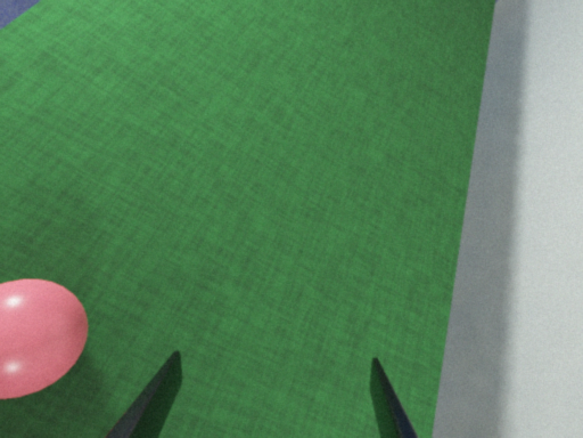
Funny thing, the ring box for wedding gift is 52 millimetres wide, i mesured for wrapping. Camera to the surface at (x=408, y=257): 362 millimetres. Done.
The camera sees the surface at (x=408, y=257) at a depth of 362 millimetres.
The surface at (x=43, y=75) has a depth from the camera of 285 millimetres.
